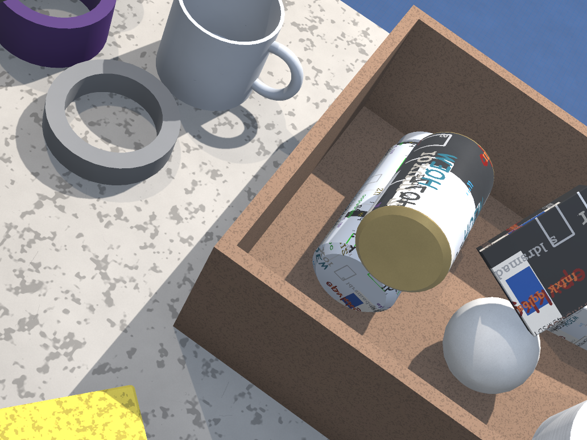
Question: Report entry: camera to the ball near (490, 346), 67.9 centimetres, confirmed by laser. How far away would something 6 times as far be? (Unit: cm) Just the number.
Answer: 407.4

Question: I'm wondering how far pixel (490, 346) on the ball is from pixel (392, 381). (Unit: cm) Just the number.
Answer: 12.6

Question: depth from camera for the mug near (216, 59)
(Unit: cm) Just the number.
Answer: 74

